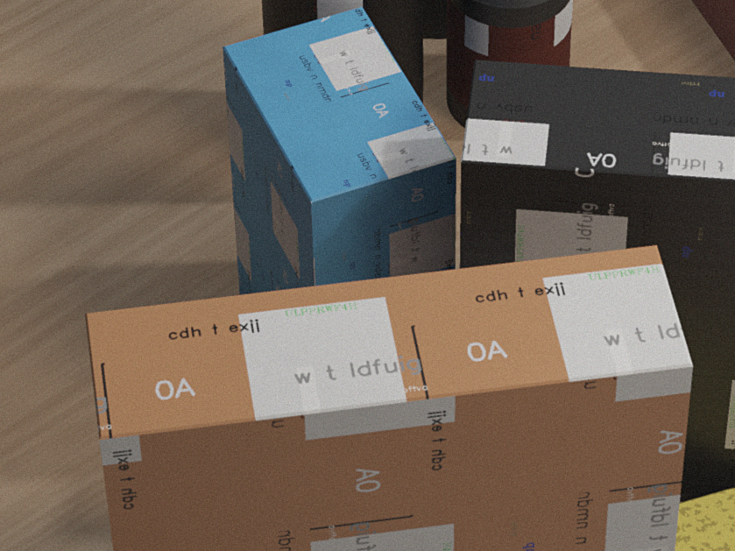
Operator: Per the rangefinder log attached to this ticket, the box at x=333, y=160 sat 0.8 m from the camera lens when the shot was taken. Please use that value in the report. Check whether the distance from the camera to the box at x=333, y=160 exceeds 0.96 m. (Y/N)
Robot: N
